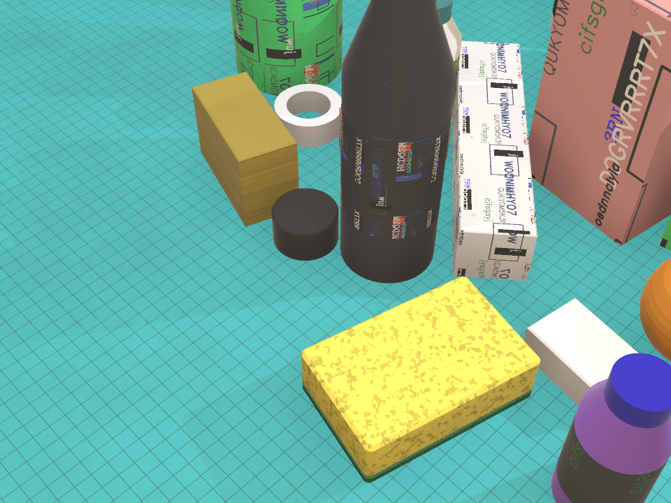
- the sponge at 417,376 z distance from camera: 450 mm
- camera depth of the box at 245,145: 537 mm
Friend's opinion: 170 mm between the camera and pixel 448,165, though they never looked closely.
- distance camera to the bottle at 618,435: 377 mm
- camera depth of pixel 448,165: 612 mm
